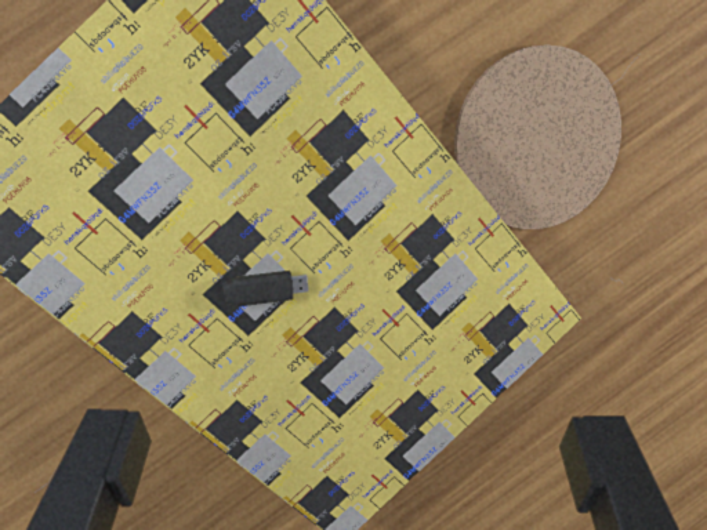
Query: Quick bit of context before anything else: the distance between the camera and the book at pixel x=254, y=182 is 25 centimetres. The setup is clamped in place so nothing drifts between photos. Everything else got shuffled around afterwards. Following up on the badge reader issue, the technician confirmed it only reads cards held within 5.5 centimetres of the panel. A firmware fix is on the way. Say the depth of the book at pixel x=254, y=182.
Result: 25 centimetres
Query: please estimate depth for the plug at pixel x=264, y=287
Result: 25.5 centimetres
